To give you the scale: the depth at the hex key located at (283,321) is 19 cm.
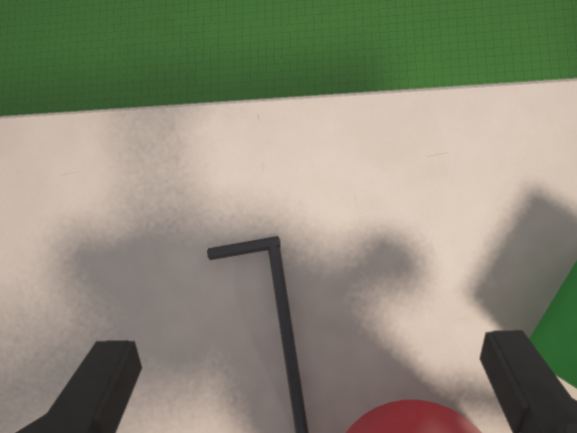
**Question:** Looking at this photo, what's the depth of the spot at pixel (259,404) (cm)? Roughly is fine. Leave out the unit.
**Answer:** 19

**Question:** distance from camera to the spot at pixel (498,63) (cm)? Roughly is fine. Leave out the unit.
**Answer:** 109

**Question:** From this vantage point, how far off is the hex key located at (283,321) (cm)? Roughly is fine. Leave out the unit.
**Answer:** 19

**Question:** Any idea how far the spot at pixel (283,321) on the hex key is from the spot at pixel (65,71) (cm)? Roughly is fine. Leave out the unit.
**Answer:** 137

